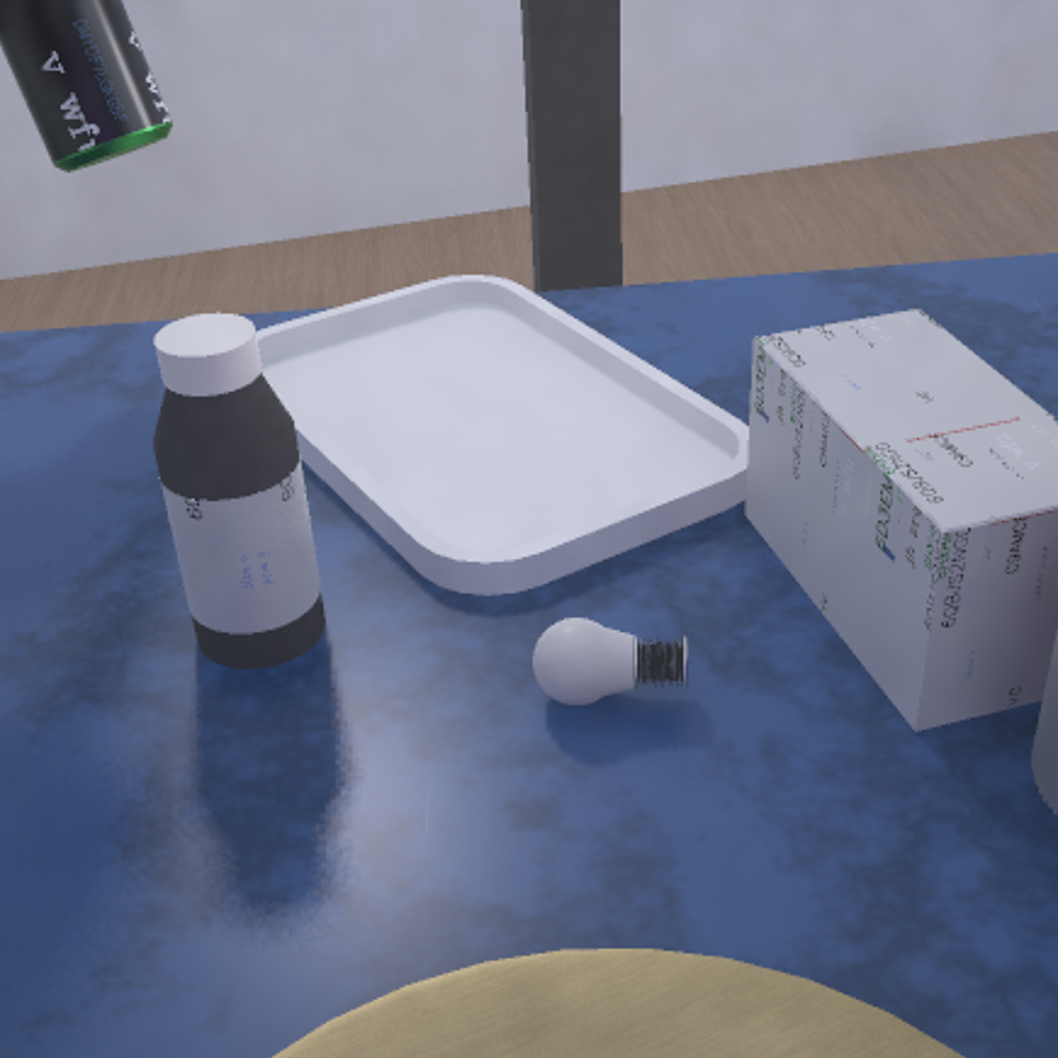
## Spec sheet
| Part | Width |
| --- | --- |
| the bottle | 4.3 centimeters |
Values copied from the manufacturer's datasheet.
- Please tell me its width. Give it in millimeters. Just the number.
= 43
